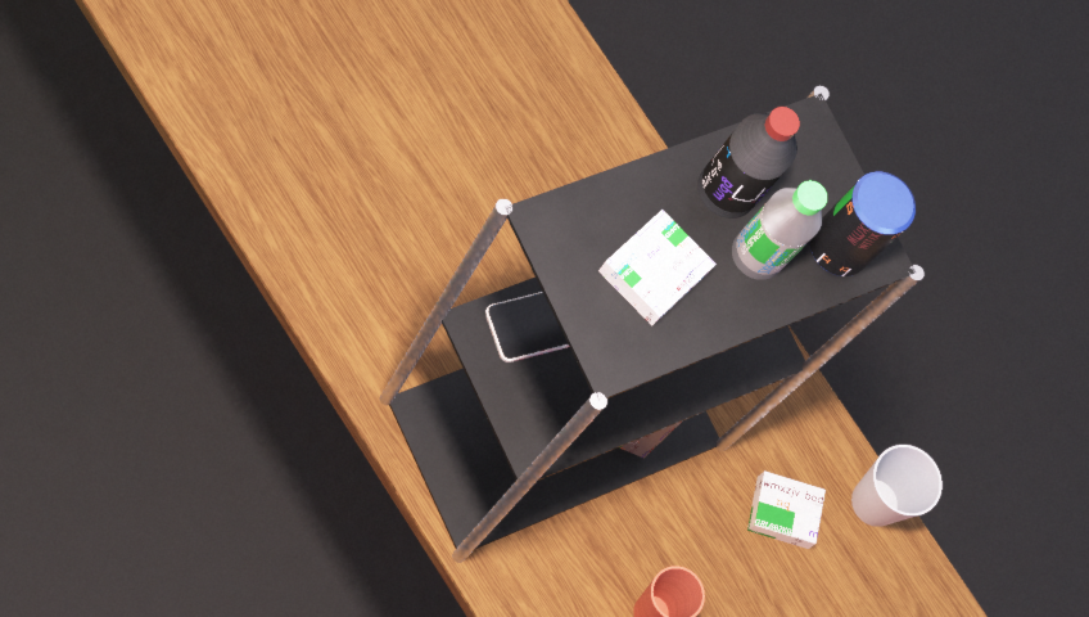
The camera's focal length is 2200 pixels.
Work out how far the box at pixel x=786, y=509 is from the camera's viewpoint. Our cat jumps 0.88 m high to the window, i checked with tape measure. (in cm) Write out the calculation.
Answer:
True span ~ 9.0 cm
Edges: (753, 500), (820, 520)
Span in the image = sqrt((820 - 753)**2 + (520 - 500)**2) = 70 px
Distance = focal length * true span / span in the image = 2200 * 9.0 / 70 = 282.9 cm
